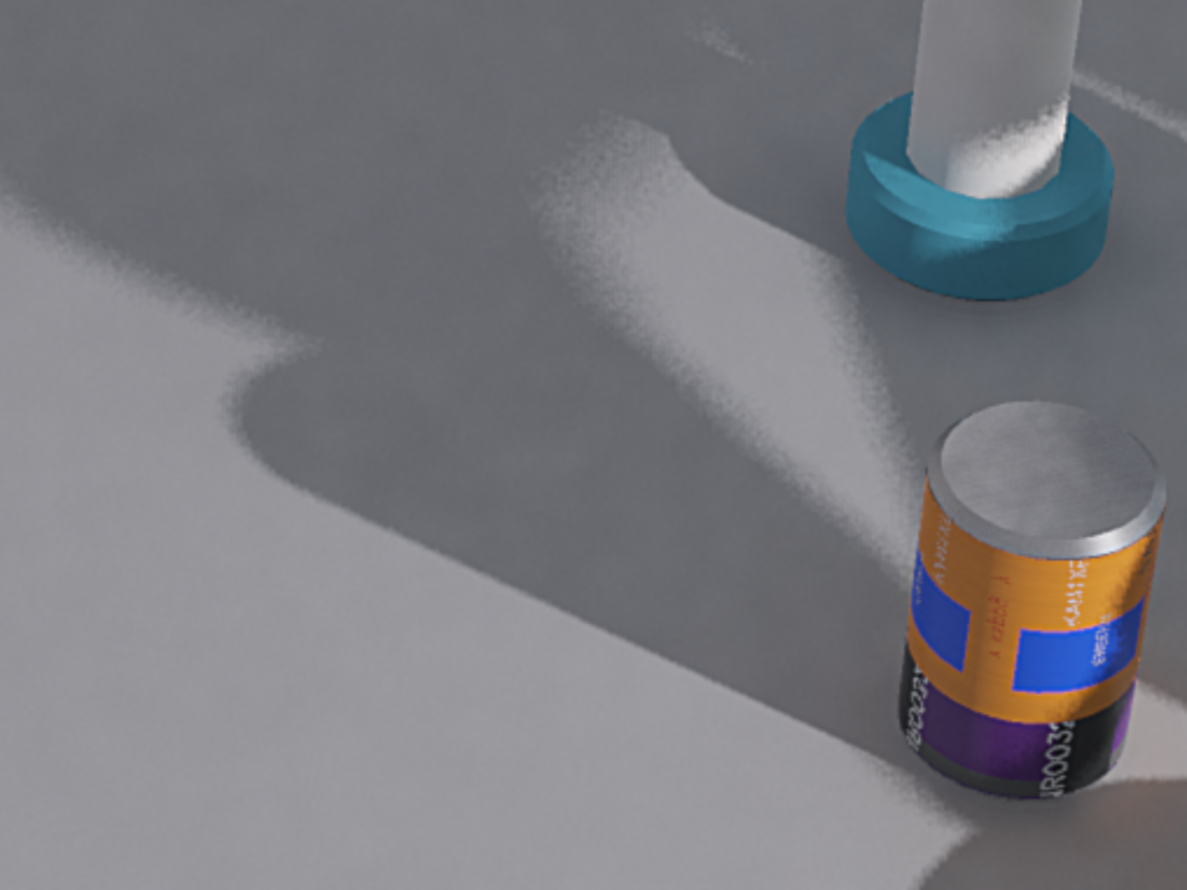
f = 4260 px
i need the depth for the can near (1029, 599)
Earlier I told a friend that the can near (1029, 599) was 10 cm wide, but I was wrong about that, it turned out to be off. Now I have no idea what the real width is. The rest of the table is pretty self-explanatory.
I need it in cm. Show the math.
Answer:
Physical size: about 7.2 cm
Opposite edges: (912, 586), (1146, 615)
Size in pixels = sqrt((1146 - 912)^2 + (615 - 586)^2) = 236 px
Distance = focal length * physical size / size in pixels = 4260 * 7.2 / 236 = 130.0 cm
